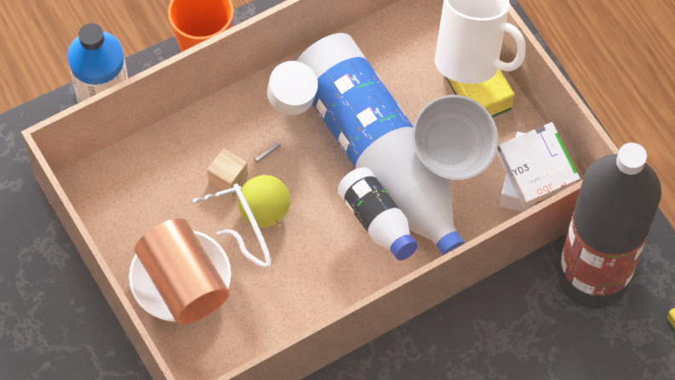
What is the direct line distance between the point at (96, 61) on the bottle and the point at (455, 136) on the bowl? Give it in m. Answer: 0.44m
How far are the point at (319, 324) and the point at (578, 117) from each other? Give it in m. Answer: 0.42m
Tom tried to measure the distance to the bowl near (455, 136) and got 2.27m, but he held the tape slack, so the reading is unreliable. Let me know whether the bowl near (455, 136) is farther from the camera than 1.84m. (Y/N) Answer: Y
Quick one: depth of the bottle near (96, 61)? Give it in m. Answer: 2.22m
